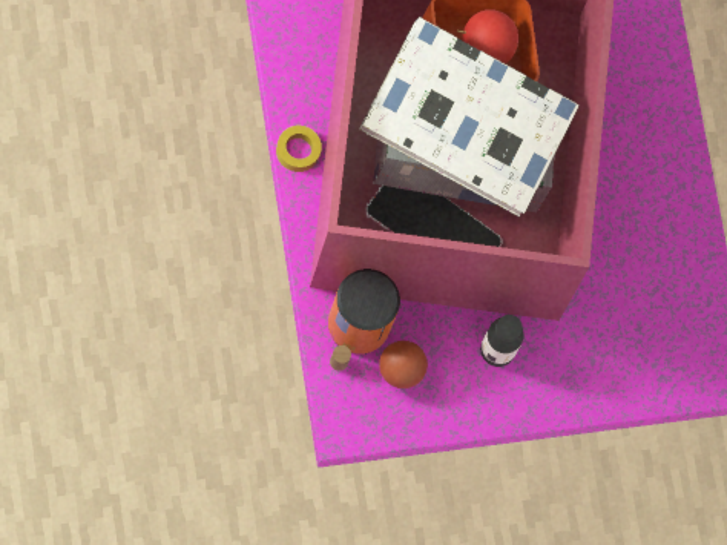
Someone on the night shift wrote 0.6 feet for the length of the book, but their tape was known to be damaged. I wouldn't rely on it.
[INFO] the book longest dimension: 0.7 feet.
